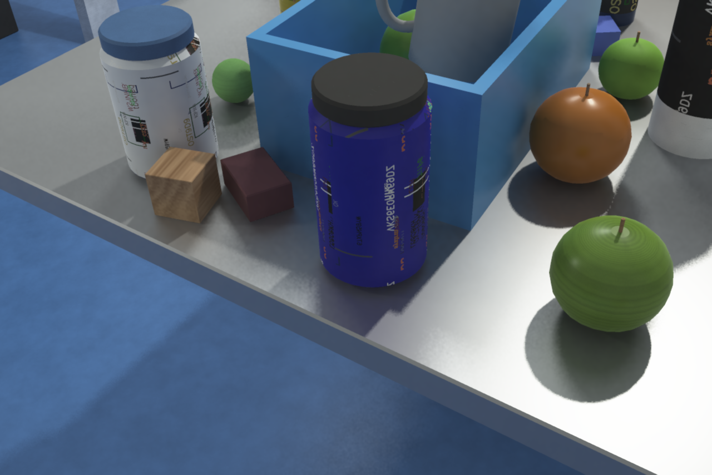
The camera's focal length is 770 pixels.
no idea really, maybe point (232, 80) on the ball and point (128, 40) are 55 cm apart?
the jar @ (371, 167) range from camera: 48 cm
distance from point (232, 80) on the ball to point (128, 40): 16 cm
